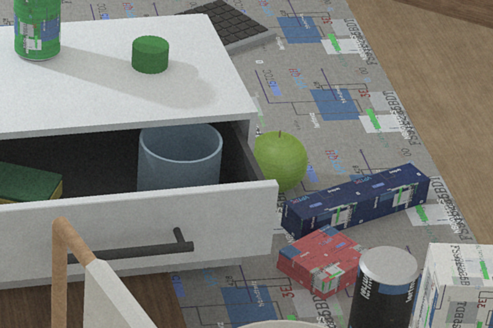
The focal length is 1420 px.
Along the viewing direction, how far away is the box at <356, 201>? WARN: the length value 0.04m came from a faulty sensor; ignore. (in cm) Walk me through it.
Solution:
True span ≈ 20.5 cm
Endpoints: (281, 225), (430, 179)
Apparent span = √((430 - 281)² + (225 - 179)²) = 156 px
Depth = focal length · true span / apparent span = 1420 · 20.5 / 156 = 186.6 cm
